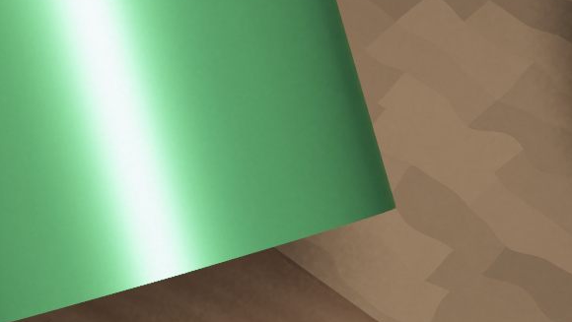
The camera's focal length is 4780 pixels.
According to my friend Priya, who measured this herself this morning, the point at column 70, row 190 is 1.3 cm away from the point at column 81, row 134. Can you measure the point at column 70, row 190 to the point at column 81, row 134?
1.3 cm
